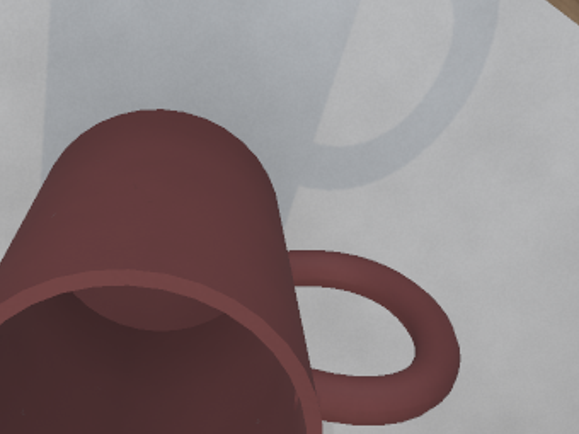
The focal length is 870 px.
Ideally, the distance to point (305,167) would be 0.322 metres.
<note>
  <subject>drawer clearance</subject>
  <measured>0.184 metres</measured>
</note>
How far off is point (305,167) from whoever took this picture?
0.253 metres.
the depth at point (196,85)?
0.242 metres.
